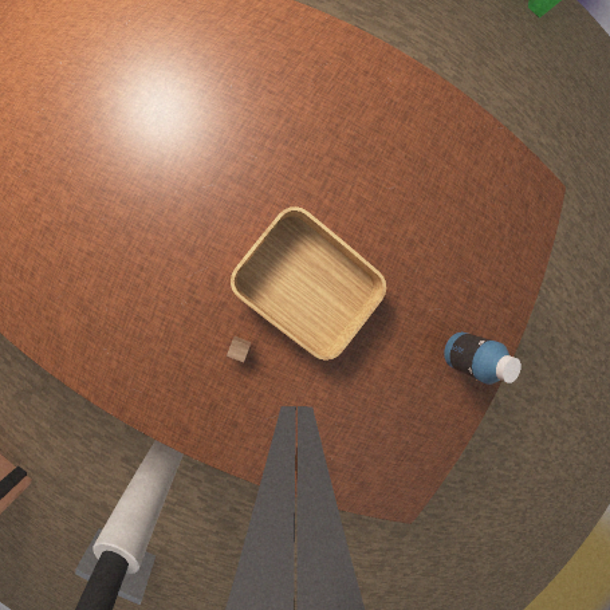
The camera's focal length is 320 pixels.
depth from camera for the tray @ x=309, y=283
The depth is 37.6 cm.
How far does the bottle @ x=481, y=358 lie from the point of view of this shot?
It's 33.2 cm away.
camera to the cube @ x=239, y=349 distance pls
The cube @ x=239, y=349 sits about 35.4 cm away.
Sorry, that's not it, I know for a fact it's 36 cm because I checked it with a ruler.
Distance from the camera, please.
The depth is 36 cm.
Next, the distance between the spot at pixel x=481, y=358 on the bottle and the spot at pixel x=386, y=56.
Straight line: 45.1 cm.
